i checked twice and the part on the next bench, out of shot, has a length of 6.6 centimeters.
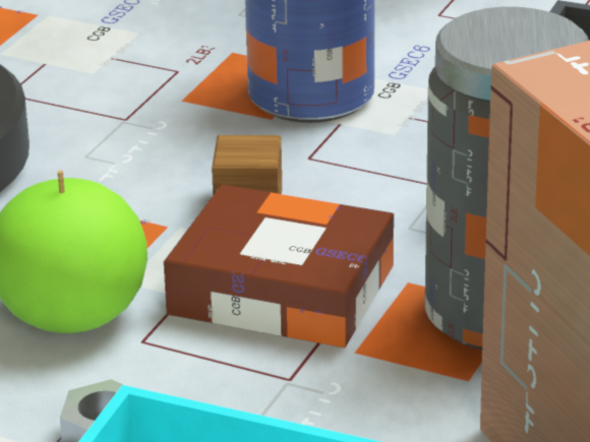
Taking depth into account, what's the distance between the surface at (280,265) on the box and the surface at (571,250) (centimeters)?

19.4 cm.

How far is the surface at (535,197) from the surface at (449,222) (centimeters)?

11.6 cm.

